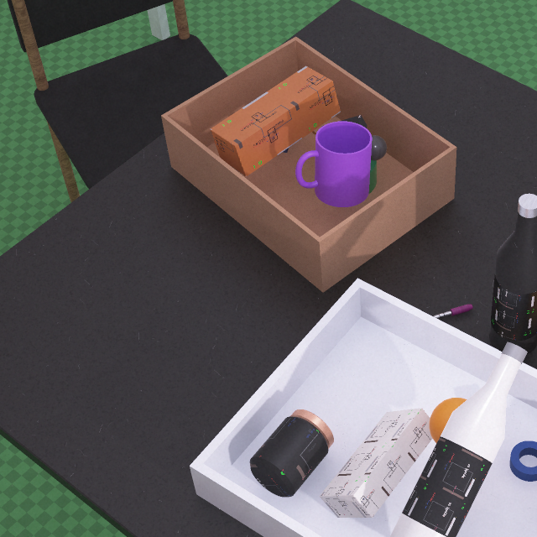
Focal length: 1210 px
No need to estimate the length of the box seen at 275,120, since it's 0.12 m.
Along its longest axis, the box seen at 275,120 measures 0.12 m.
